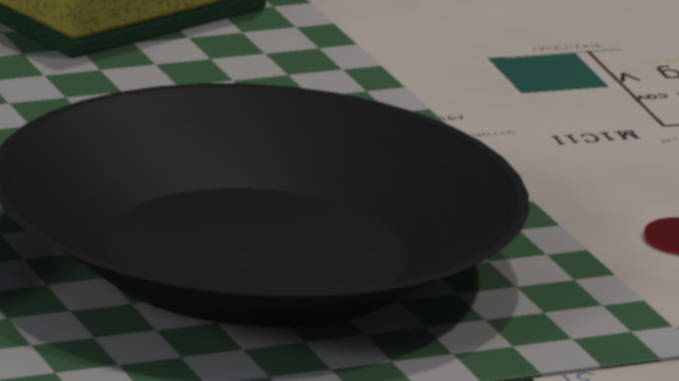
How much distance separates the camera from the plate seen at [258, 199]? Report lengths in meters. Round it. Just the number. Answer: 1.7
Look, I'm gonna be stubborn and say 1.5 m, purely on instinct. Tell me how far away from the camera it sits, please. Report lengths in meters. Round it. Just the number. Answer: 1.7
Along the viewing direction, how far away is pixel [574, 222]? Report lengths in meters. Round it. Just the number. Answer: 1.7
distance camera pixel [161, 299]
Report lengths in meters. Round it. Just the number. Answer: 1.6
